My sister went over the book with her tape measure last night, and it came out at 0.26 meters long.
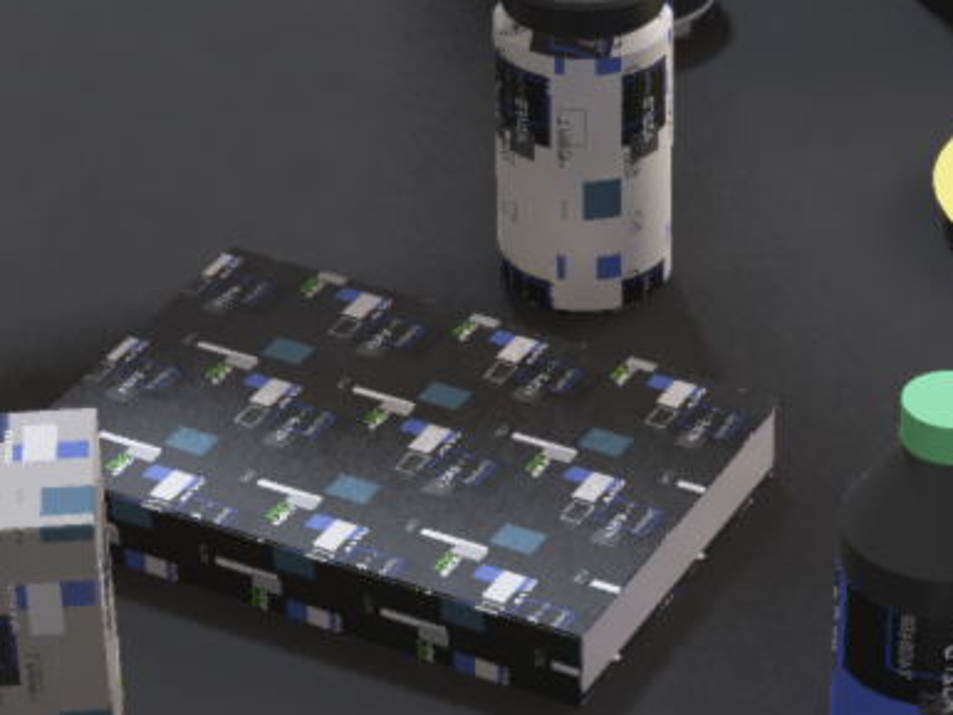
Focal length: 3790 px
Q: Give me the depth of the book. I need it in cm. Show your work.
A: Actual size ~ 26.0 cm (your figure)
Edge pixels: (78, 385), (702, 559)
Size in the image = sqrt((702 - 78)**2 + (559 - 385)**2) = 648 px
Depth = focal length * actual size / size in the image = 3790 * 26.0 / 648 = 152.1 cm
